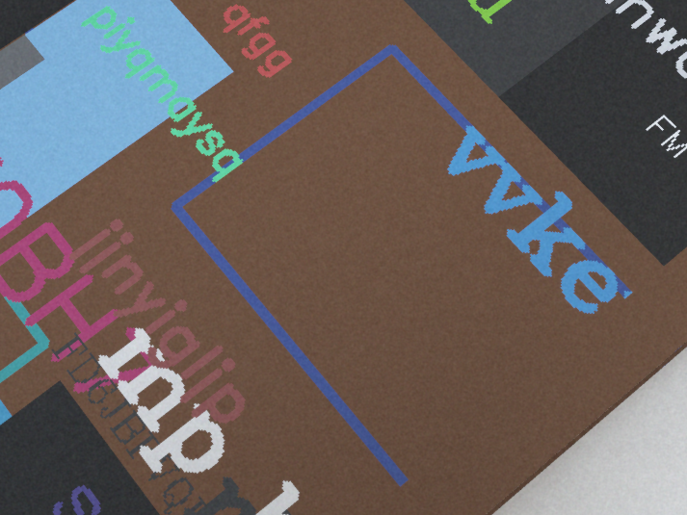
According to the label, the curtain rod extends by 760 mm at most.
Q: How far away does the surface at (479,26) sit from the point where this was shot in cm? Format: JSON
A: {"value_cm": 23.6}
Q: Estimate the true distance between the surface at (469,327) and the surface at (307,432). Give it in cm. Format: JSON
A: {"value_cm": 3.4}
